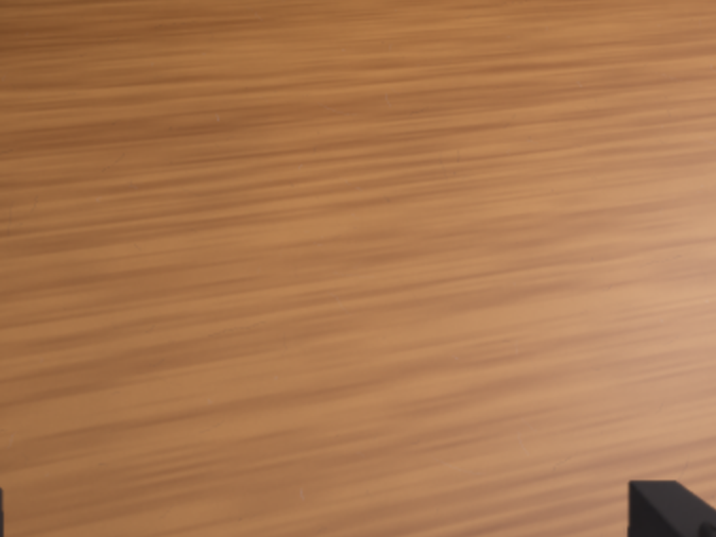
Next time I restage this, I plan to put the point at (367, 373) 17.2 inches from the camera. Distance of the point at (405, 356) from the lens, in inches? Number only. 13
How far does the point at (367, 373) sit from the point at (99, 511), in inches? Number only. 4
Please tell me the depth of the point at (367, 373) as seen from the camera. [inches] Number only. 12.7
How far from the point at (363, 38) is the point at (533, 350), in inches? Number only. 7.6
